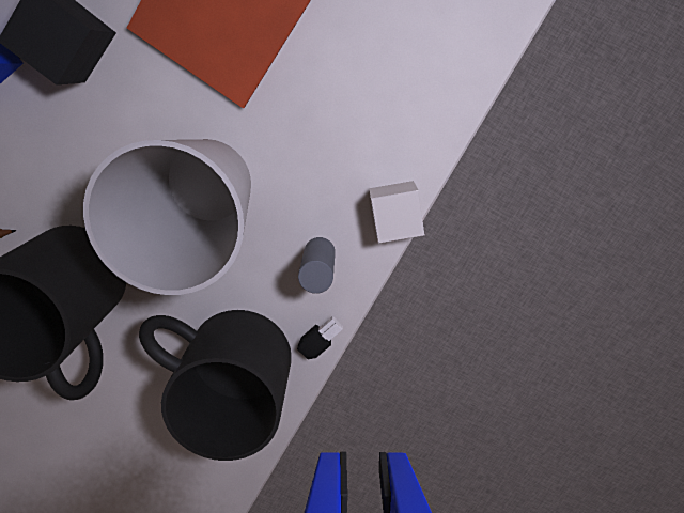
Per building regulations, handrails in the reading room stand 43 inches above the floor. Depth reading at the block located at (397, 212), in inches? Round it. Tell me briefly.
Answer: The block located at (397, 212) is at a depth of 15 inches.
